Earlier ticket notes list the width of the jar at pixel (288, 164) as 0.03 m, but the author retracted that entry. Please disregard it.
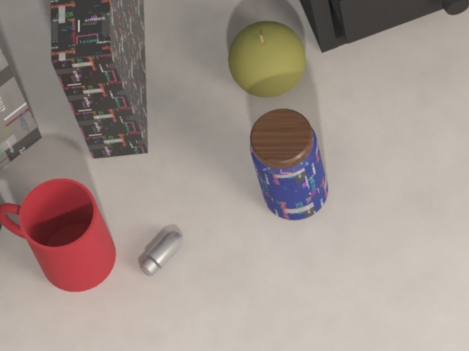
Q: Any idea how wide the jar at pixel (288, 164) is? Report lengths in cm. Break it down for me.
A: Depth ≈ 208.3 cm
Edge pixels: (256, 172), (321, 156)
Size in pixels = √((321 − 256)² + (172 − 156)²) = 67 px
Focal length ≈ 2220 px
True size = depth × size in pixels / focal length = 208.3 × 67 / 2220 = 6.3 cm
